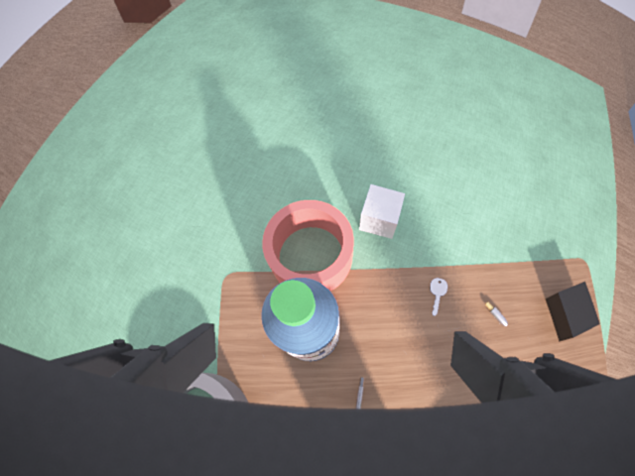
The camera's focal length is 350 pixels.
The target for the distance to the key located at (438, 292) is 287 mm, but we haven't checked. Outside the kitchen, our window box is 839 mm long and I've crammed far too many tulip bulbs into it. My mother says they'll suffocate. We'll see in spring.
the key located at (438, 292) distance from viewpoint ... 379 mm
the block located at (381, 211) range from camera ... 383 mm
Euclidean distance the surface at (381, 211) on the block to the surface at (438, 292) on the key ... 114 mm
